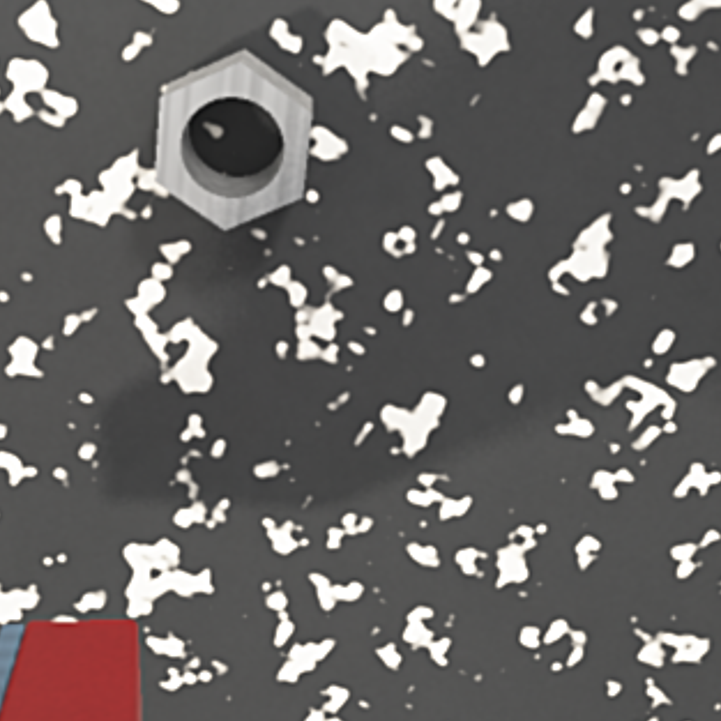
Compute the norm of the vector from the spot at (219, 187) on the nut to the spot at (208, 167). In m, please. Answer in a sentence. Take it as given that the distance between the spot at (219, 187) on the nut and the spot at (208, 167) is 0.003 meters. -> Going straight from the spot at (219, 187) on the nut to the spot at (208, 167) covers 0.003 meters.
